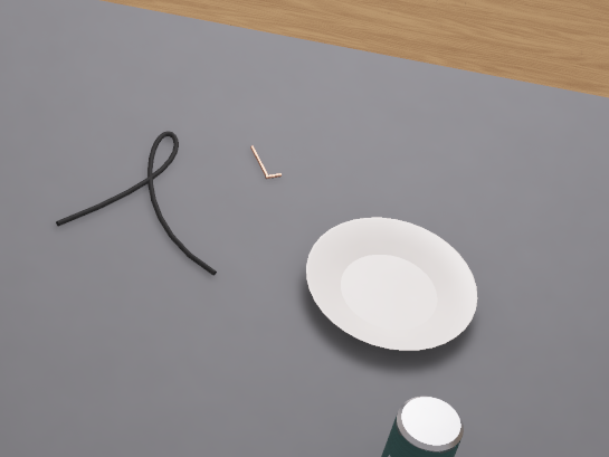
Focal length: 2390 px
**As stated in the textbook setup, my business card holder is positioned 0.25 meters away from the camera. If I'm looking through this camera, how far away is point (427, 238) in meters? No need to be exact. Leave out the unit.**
2.6

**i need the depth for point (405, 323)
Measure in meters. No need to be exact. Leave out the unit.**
2.5

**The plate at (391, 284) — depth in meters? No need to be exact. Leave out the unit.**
2.5

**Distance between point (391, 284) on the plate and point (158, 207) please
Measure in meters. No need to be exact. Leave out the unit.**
0.3

